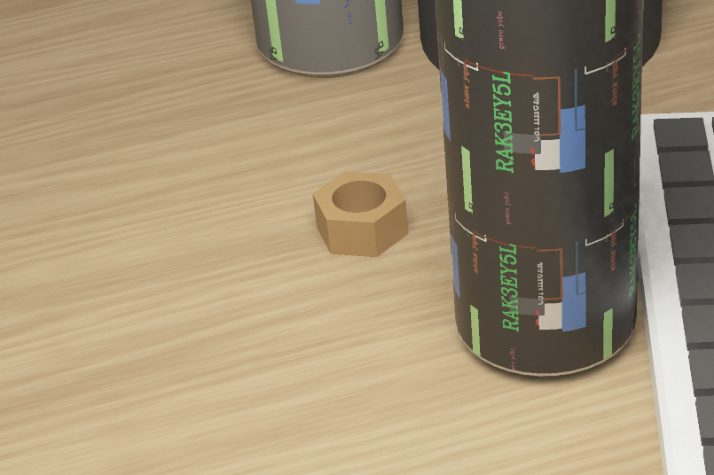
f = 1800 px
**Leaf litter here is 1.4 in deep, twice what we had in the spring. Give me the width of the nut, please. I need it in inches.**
1.1 in.

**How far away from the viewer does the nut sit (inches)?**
21.8 in.

